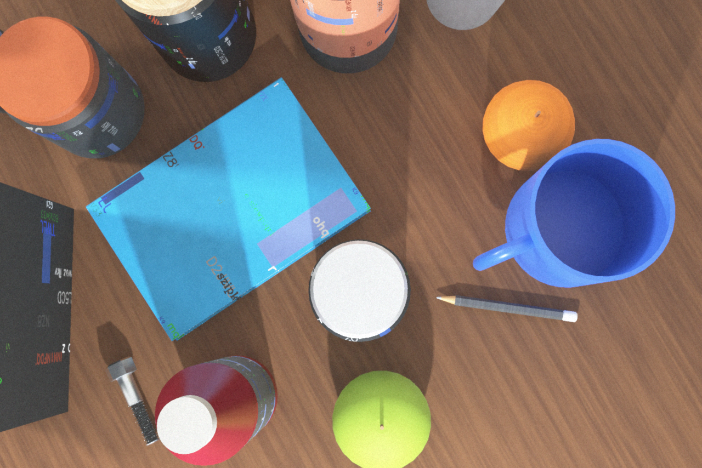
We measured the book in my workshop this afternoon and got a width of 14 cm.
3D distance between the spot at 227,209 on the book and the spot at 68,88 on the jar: 17 cm
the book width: 14 cm
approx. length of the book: 20 cm
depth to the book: 73 cm
